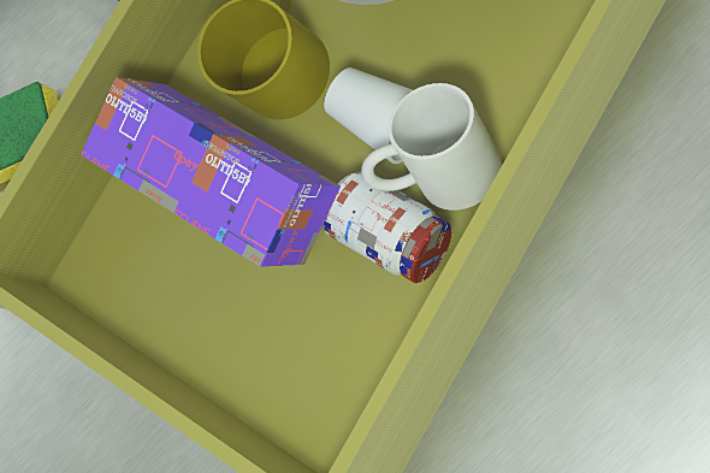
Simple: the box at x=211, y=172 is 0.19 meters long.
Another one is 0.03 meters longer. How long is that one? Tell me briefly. Going by the figure you gave, it's 0.22 meters.
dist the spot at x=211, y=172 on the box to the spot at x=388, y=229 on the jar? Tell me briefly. I get 0.13 meters.
